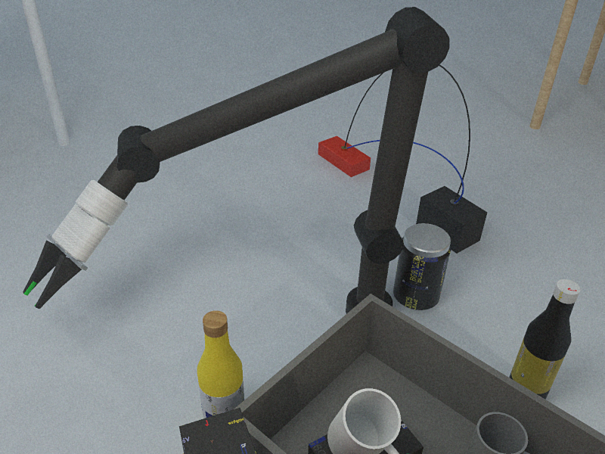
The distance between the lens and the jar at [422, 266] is 1007 millimetres.
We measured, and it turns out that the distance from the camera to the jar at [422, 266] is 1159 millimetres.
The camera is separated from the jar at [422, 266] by 1159 millimetres.
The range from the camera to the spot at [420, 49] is 850 millimetres.
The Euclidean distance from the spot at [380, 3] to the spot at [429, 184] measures 1518 millimetres.
